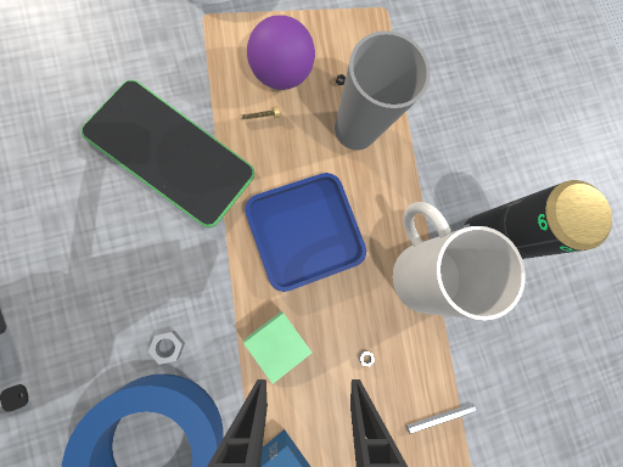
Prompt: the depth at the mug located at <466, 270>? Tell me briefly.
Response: Roughly 0.386 m from the viewpoint.

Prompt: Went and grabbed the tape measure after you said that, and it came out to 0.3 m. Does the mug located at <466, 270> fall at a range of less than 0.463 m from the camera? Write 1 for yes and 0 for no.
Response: 1

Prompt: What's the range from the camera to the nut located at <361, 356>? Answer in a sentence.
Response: That's 0.291 m.

